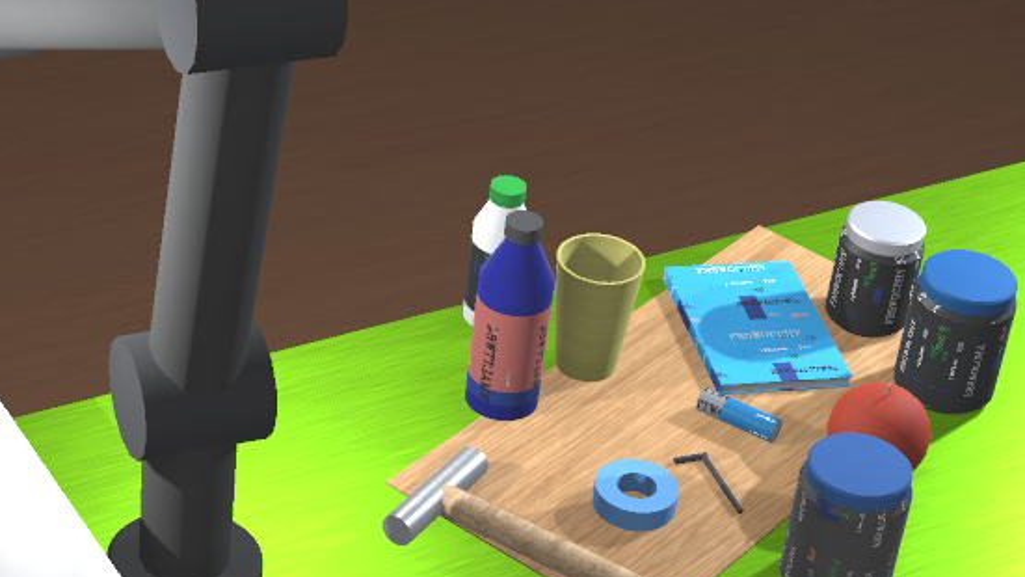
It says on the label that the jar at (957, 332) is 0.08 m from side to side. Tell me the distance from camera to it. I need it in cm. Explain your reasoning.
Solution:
Real size = 8.0 cm, as given
Edge pixels: (905, 319), (1005, 344)
Size in the image = √((1005 − 905)² + (344 − 319)²) = 103 px
Focal length ≈ 2720 px
Depth = focal length × real size / size in the image = 2720 × 8.0 / 103 = 211.3 cm
